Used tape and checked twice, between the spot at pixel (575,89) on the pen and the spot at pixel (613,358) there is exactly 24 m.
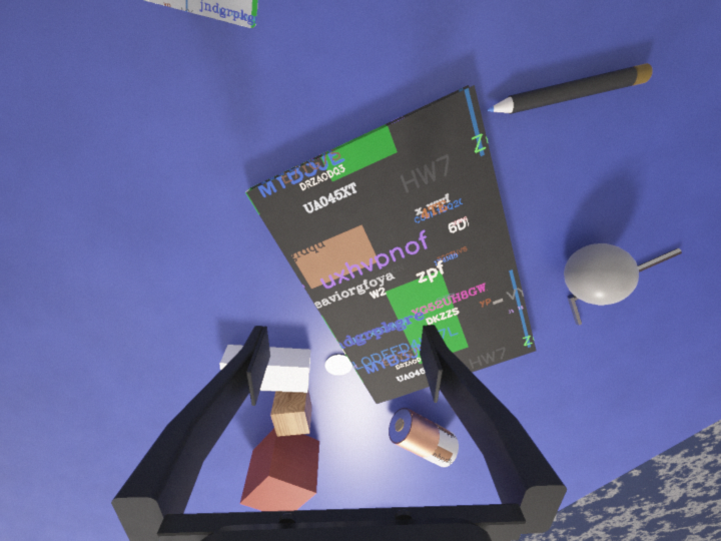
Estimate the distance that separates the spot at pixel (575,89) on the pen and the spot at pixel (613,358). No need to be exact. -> About 24 centimeters, going by the photo. Is 24 m a typo?
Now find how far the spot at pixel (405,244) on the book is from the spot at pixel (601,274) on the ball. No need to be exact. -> Just about 13 centimeters.
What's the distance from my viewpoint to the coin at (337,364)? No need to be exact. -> Maybe 29 centimeters.
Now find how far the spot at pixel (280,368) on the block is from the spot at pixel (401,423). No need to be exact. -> The distance is about 13 centimeters.
